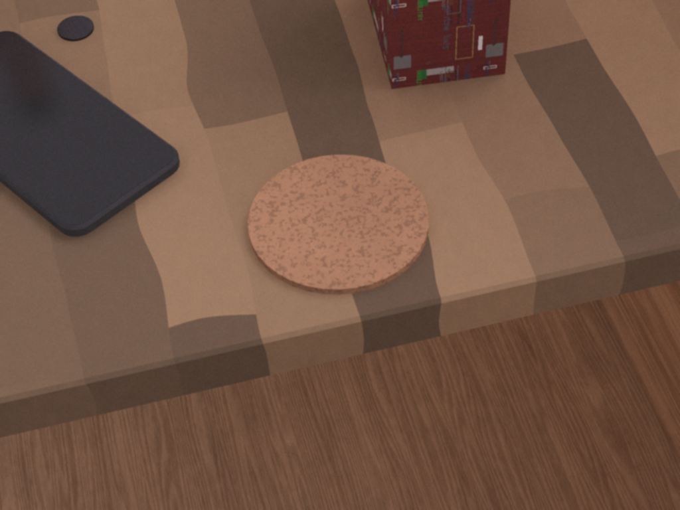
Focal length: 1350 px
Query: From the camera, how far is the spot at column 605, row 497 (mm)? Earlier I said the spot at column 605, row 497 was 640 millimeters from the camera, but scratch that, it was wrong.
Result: That's 1447 millimeters.
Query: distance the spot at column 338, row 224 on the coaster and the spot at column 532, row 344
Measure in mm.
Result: approx 942 millimeters
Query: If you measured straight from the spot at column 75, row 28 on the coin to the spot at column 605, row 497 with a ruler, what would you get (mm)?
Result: roughly 884 millimeters
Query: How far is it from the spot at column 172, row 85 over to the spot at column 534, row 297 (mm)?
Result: That's roughly 237 millimeters.
